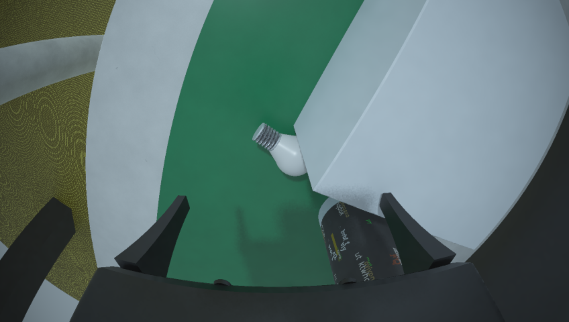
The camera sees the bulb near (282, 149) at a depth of 17.3 centimeters.
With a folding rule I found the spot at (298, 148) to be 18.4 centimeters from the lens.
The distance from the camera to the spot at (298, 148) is 18.4 centimeters.
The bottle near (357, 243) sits 17.8 centimeters from the camera.
